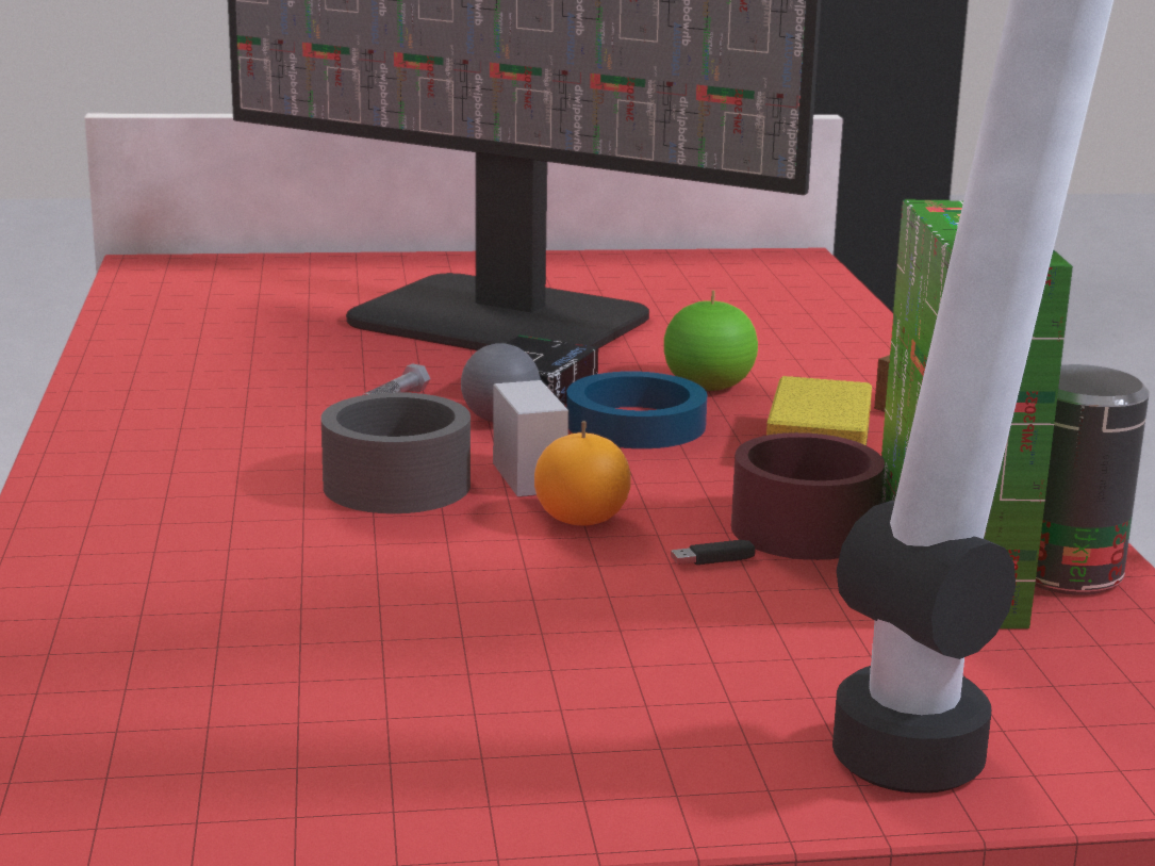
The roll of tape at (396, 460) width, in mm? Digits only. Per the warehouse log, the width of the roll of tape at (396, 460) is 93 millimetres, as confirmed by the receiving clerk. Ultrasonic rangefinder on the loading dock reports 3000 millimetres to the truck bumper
93
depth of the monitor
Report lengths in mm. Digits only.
1467
